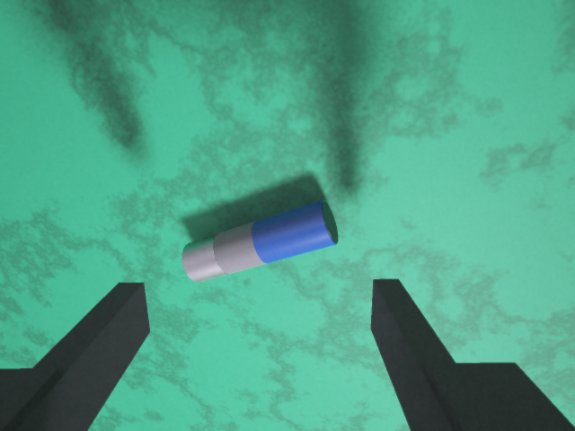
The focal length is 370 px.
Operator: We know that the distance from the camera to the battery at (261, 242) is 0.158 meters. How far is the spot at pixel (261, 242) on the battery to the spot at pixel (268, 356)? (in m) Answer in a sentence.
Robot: Going straight from the spot at pixel (261, 242) on the battery to the spot at pixel (268, 356) covers 0.093 meters.
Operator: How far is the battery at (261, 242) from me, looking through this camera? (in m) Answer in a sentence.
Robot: The z-distance from the camera to the battery at (261, 242) is 0.158 meters.
